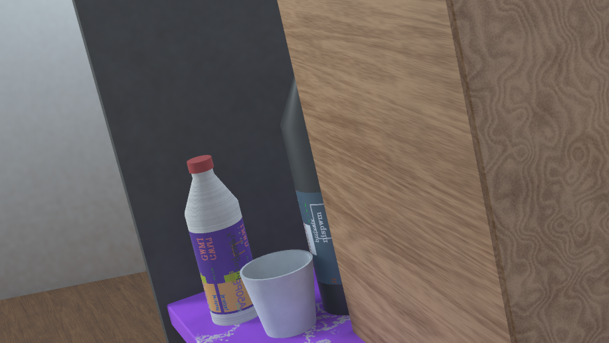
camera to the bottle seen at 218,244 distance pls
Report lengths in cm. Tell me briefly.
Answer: The bottle seen at 218,244 sits 137.3 cm from the camera.
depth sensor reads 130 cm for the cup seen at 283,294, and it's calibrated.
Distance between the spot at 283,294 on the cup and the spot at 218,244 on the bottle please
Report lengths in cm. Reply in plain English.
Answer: Straight-line distance, the spot at 283,294 on the cup to the spot at 218,244 on the bottle: 11.6 cm.
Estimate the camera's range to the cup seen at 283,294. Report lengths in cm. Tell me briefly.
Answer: The depth of the cup seen at 283,294 is 130 cm.
